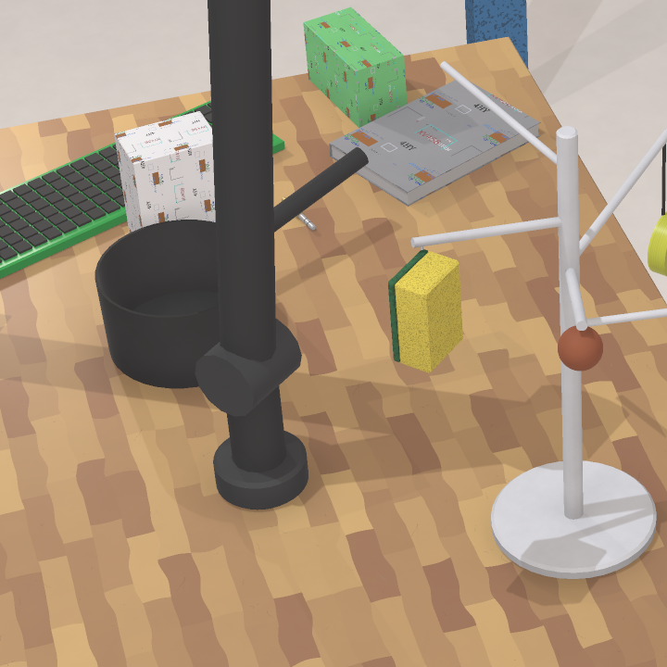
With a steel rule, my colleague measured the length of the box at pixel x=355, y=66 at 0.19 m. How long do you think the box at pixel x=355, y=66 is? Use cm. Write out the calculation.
Real size = 19.0 cm, as given
No estimate is needed, so the answer is 19.0 cm.
